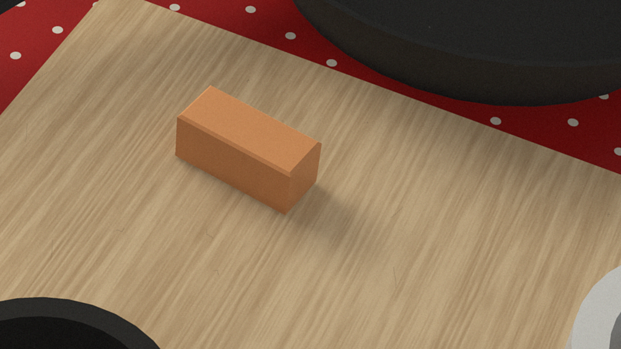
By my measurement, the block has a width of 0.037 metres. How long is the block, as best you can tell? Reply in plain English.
0.069 metres.

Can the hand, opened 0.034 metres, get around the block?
Nope

